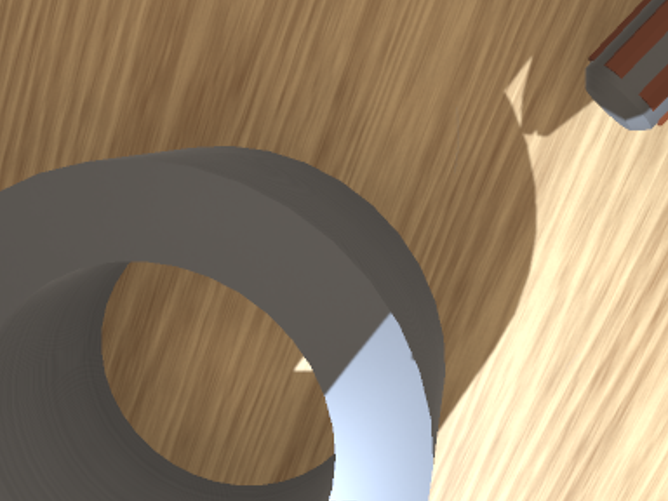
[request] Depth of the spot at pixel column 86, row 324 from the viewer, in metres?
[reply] 0.19 metres
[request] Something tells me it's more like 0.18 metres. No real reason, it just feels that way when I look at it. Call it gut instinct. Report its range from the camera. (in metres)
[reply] 0.19 metres
